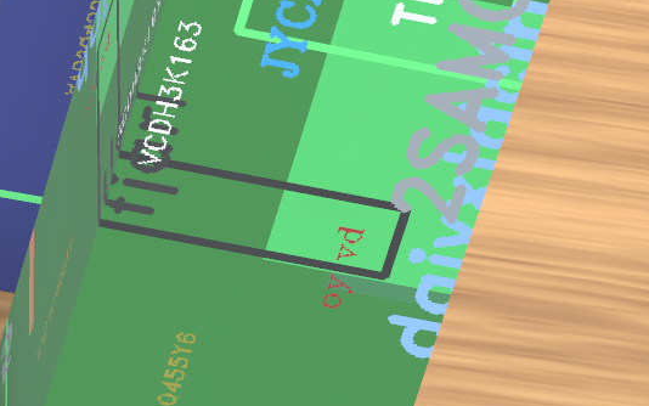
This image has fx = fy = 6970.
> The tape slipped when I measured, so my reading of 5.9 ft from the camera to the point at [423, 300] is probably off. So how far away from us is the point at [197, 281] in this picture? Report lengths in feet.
The range from the camera to the point at [197, 281] is 4.4 ft.
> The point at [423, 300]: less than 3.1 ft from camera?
No.
